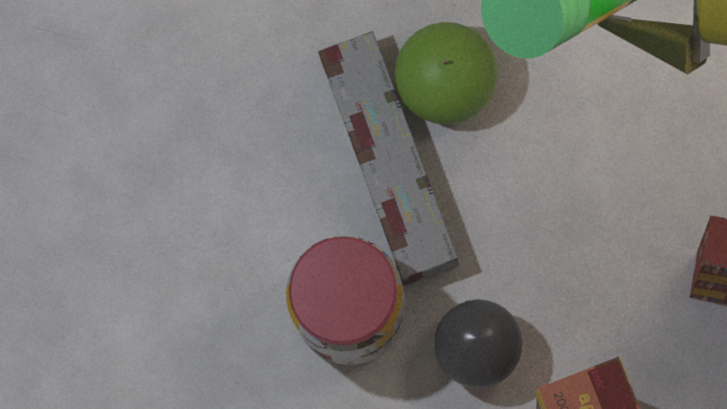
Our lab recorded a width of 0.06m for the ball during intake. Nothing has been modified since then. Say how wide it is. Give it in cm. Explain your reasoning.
Physical span ≈ 6.0 cm (from the question)
Answer: 6.0 cm
